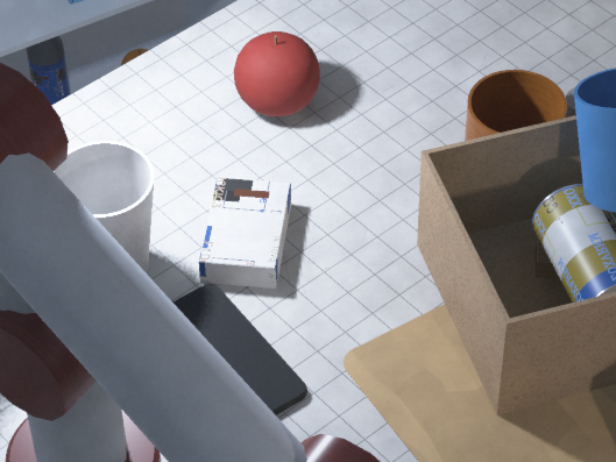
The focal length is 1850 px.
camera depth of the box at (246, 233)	5.4 feet
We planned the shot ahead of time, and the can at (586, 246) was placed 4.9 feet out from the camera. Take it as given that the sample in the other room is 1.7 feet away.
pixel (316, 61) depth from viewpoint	5.6 feet
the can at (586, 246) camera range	4.9 feet
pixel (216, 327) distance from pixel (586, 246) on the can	1 foot
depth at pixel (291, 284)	5.2 feet
